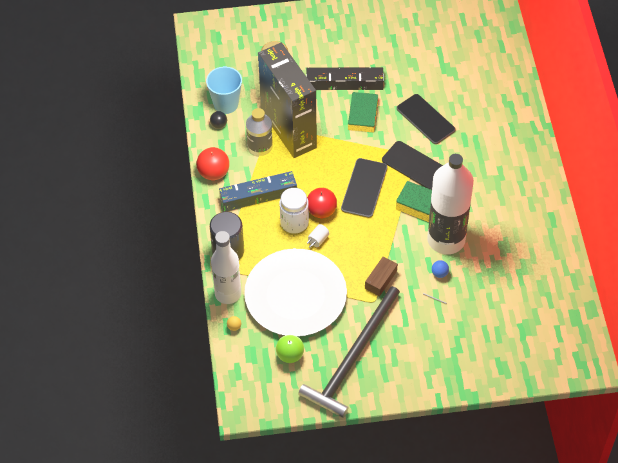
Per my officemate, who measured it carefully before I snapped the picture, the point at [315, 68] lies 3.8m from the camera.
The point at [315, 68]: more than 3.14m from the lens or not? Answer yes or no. Yes
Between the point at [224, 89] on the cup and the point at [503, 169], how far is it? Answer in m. It comes to 0.71m.
